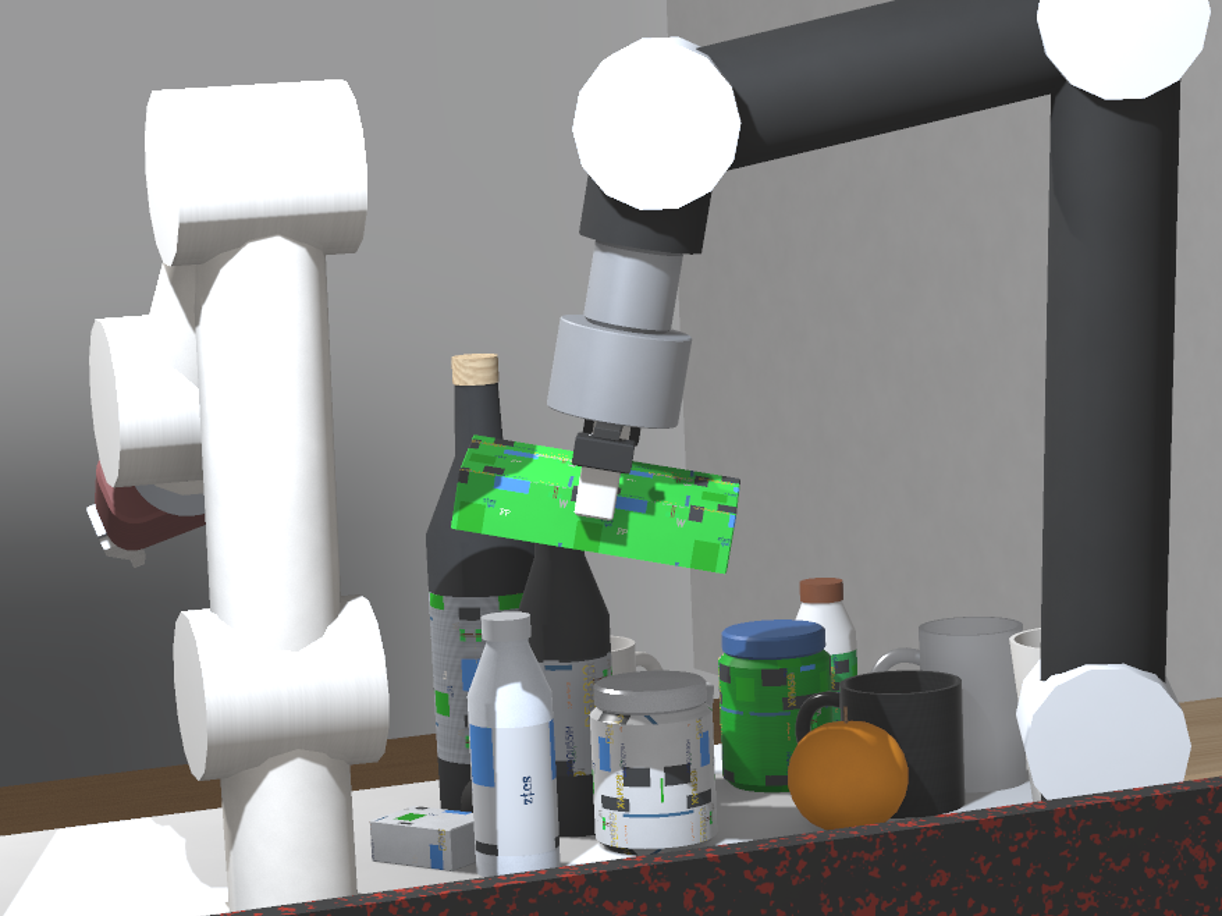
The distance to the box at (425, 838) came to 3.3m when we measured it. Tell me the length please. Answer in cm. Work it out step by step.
Depth ≈ 330.0 cm (from the question)
Opposite edges: (371, 831), (473, 843)
Apparent size = √((473 − 371)² + (843 − 831)²) = 103 px
Focal length ≈ 3850 px
Physical size = depth × apparent size / focal length = 330.0 × 103 / 3850 = 8.8 cm
